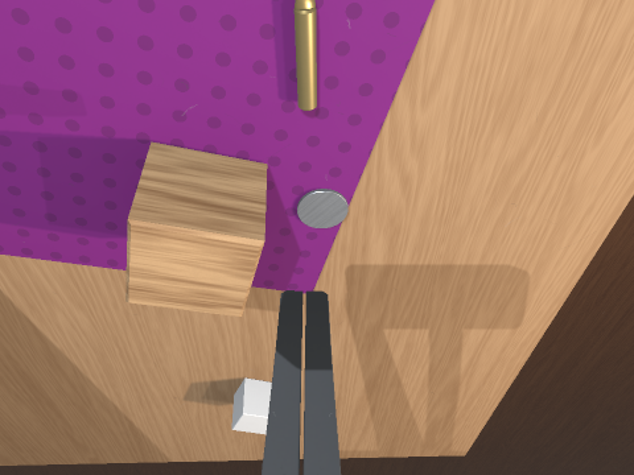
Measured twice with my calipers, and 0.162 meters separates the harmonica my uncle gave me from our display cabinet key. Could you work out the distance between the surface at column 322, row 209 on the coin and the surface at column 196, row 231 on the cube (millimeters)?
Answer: 77 millimeters.
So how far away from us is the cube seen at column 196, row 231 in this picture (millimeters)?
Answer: 187 millimeters.
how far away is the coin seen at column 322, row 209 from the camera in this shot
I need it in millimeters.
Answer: 247 millimeters.
